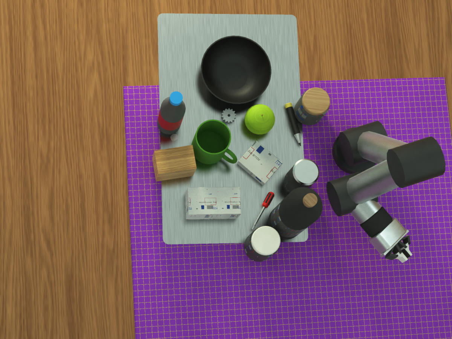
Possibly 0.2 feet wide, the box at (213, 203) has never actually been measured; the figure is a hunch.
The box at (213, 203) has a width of 0.3 feet.
